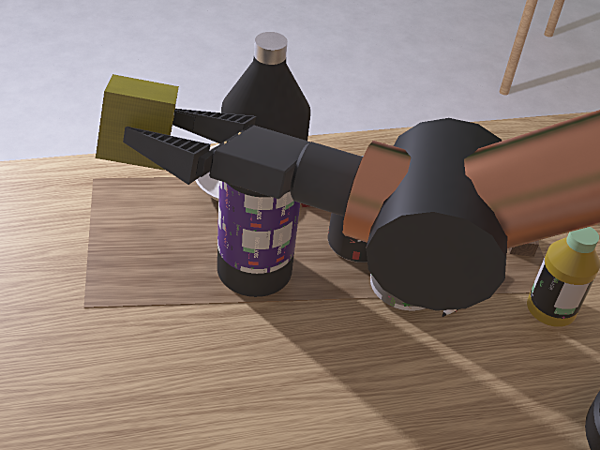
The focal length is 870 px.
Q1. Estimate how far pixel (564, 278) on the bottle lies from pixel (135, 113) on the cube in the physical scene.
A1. 49.8 centimetres.

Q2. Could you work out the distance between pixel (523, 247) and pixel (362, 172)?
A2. 45 centimetres.

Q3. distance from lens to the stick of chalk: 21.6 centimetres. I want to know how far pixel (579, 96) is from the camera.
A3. 258.1 centimetres.

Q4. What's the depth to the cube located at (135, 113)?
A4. 72 centimetres.

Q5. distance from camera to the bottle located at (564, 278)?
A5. 94.5 centimetres.

